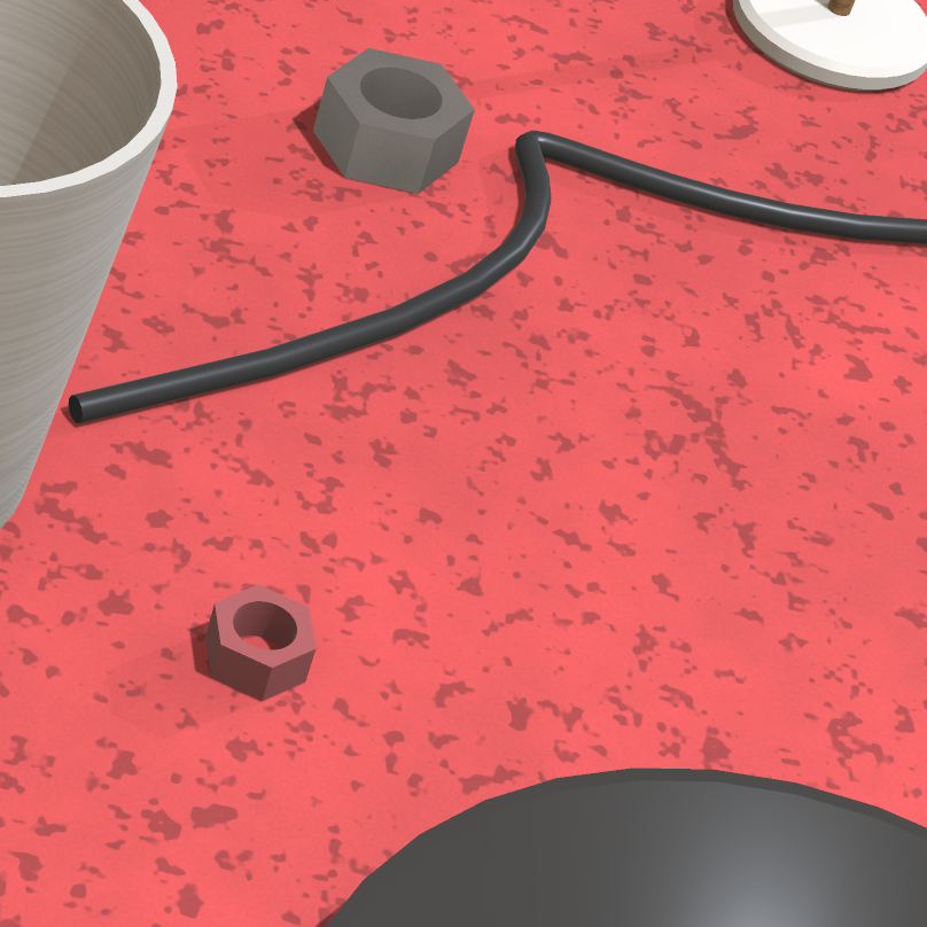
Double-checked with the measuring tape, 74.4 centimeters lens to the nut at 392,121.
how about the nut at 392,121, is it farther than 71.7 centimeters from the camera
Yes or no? Yes
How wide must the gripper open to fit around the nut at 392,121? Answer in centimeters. Roughly 4 centimeters
